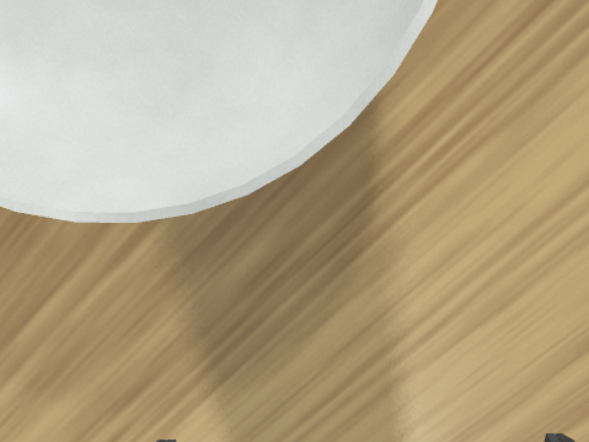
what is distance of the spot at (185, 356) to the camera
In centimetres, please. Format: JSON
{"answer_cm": 20.8}
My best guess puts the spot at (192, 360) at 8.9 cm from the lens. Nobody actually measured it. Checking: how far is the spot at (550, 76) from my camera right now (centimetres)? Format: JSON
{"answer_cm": 16.7}
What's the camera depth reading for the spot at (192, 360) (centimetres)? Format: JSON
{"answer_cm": 20.8}
